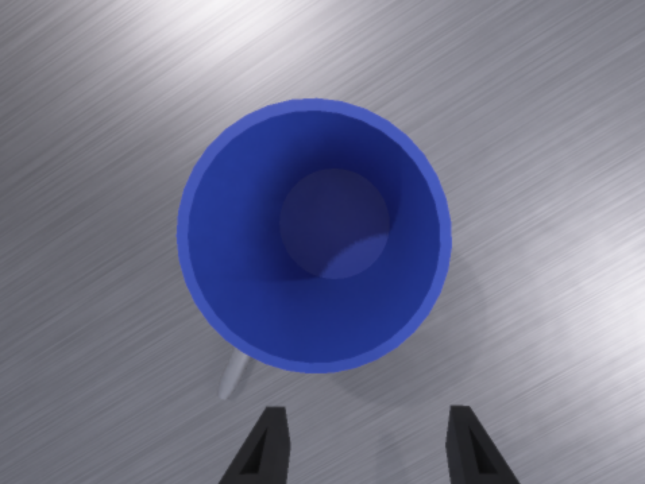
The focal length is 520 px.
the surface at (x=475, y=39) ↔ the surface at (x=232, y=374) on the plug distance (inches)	6.5
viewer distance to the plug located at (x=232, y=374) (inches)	8.5
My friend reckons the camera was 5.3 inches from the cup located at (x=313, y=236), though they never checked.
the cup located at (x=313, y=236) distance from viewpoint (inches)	8.3
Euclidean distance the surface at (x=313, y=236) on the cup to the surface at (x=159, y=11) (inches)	4.2
